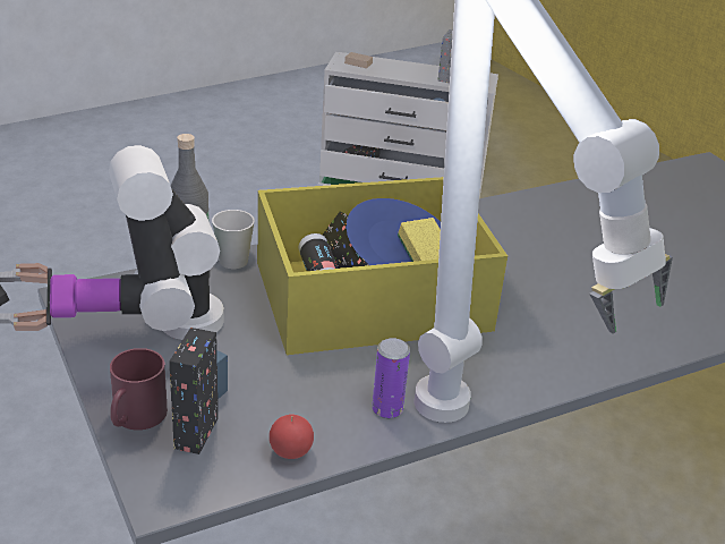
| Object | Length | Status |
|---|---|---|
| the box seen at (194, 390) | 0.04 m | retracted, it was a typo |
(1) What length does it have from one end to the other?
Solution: 0.2 m.
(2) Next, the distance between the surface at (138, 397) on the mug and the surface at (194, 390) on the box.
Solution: 0.12 m.
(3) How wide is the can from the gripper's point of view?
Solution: 0.05 m.
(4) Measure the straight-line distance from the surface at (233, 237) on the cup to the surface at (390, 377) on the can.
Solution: 0.51 m.
